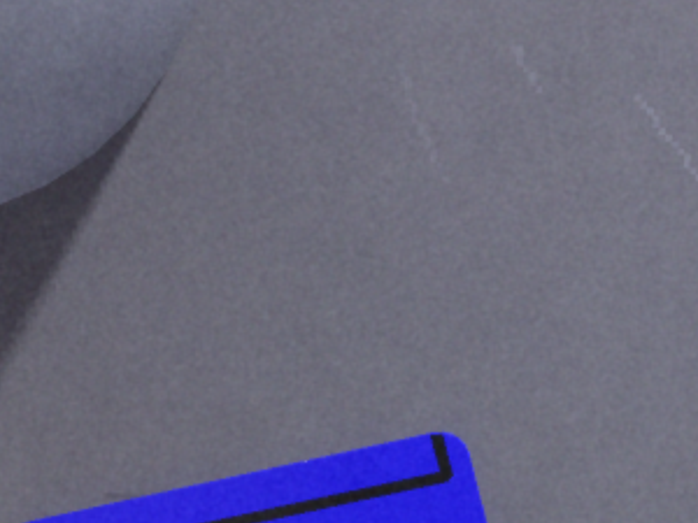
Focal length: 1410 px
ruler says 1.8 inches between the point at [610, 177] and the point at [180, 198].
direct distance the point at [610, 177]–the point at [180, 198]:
1.8 inches
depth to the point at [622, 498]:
6 inches
